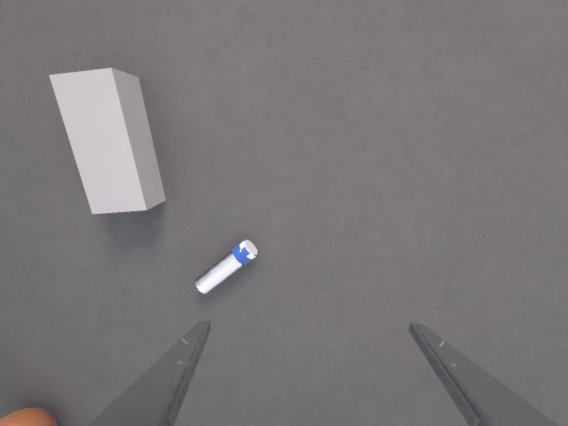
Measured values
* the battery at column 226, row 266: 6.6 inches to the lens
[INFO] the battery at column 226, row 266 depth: 6.6 inches
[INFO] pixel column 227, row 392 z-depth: 8.5 inches
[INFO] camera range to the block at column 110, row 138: 5.4 inches
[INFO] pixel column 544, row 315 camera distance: 7.1 inches
